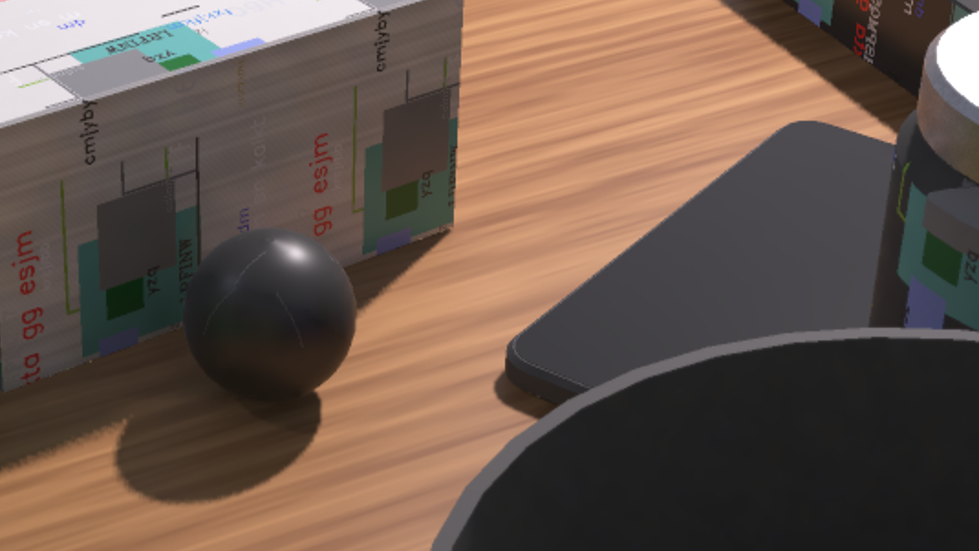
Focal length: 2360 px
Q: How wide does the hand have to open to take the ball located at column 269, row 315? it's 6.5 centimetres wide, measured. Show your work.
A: Actual span ≈ 6.5 cm, as given
So the width is 6.5 cm.
